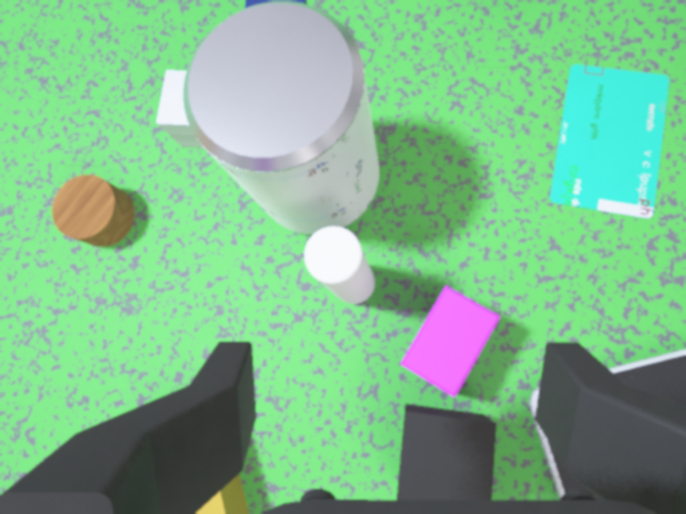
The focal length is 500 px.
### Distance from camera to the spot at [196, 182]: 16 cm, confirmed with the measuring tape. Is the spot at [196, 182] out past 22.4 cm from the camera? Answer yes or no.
no

